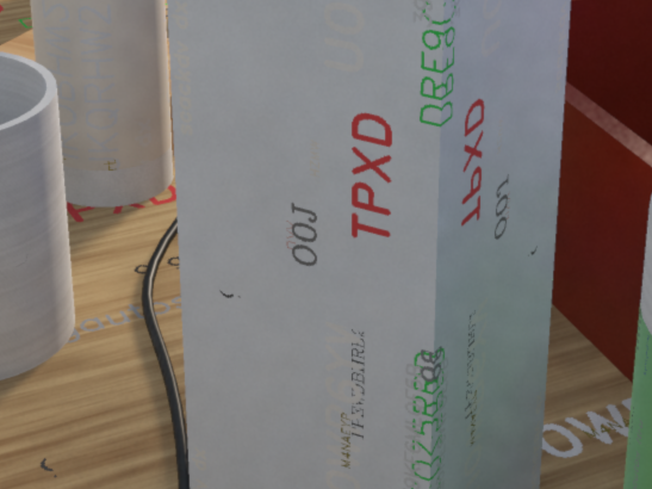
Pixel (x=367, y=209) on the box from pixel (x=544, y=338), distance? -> 0.091 metres
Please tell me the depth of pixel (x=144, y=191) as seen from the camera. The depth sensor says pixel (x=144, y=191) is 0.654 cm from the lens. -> It looks closer to 0.654 metres, so I'd double-check that 0.654 cm.
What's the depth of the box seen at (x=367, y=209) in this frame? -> 0.376 metres
